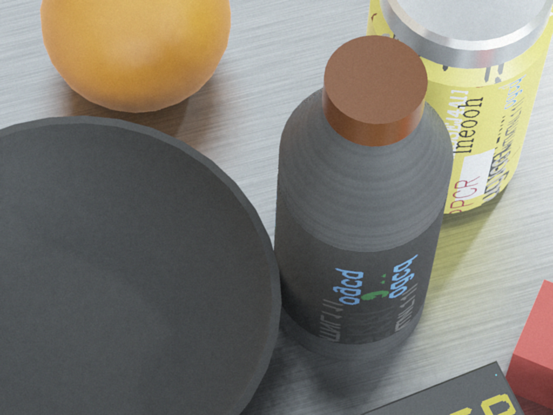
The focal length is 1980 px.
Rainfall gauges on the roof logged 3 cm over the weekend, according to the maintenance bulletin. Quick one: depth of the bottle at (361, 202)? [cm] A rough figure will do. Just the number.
59
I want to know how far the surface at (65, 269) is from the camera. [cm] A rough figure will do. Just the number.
69
